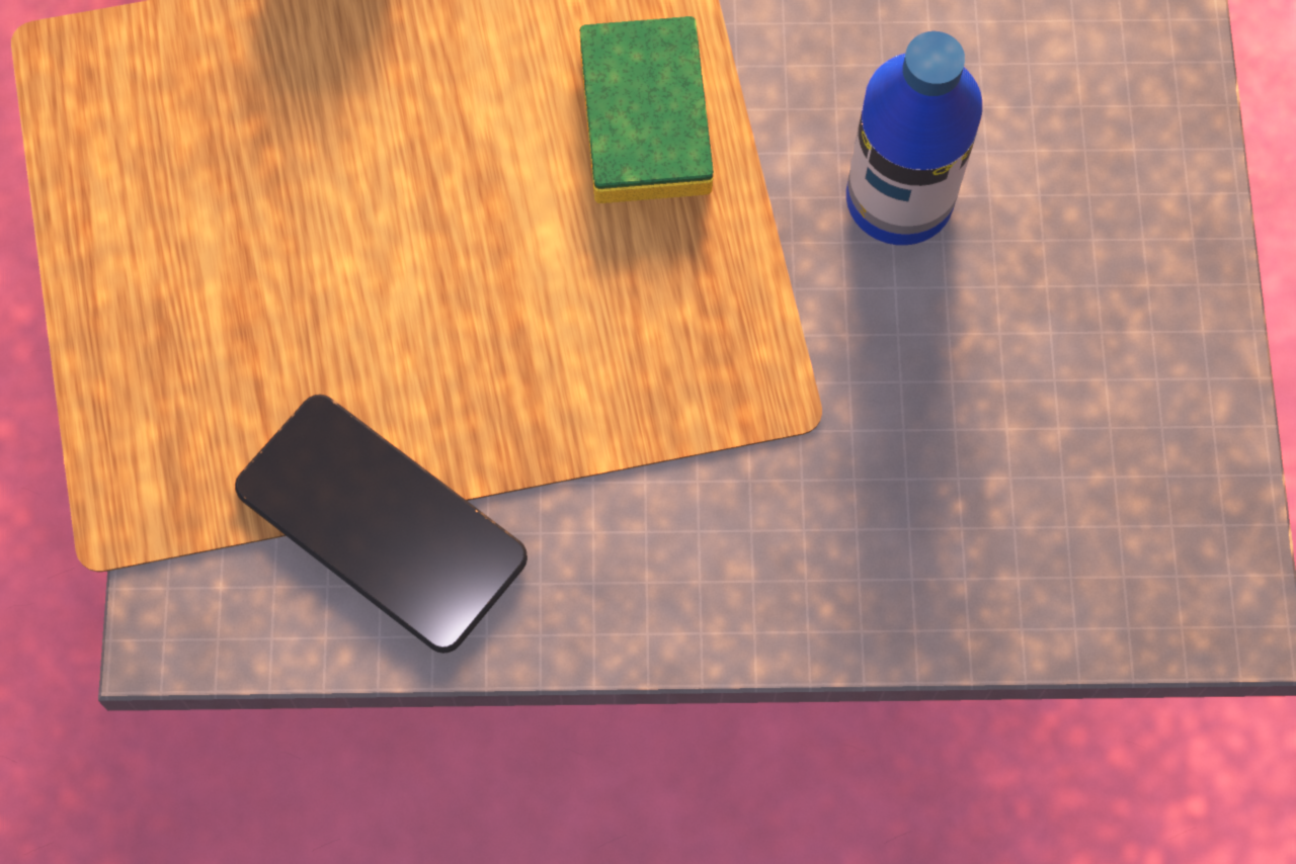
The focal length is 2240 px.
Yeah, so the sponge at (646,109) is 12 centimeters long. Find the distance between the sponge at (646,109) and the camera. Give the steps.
Actual size ≈ 12.0 cm (as stated)
Opposite edges: (638, 20), (655, 198)
Size in the image = √((655 − 638)² + (198 − 20)²) = 179 px
Depth = focal length × actual size / size in the image = 2240 × 12.0 / 179 = 150.2 cm
